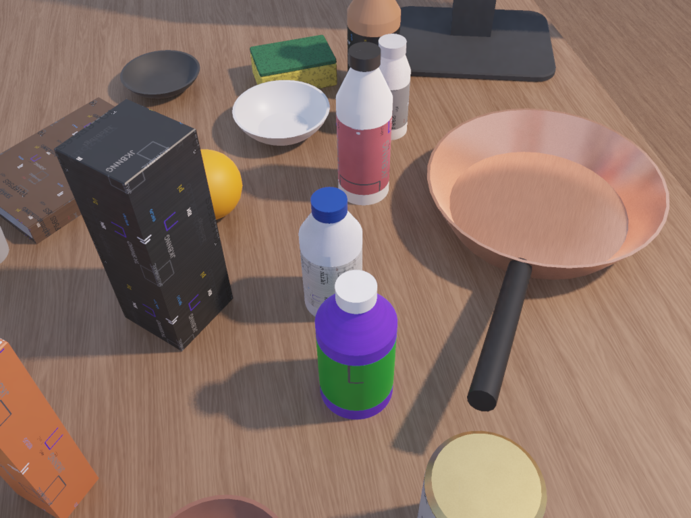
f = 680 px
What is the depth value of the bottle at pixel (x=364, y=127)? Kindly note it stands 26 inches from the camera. 26 inches.
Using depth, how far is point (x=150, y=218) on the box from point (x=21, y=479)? About 7.9 inches.
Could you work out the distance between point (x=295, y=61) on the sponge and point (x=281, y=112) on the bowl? About 2.7 inches.
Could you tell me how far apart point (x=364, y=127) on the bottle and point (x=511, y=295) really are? About 8.5 inches.
